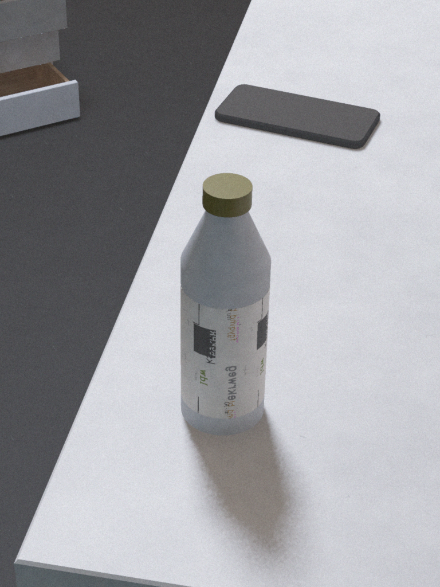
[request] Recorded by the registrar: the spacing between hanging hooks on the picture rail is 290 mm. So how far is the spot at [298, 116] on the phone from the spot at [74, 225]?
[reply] My estimate is 1047 mm.
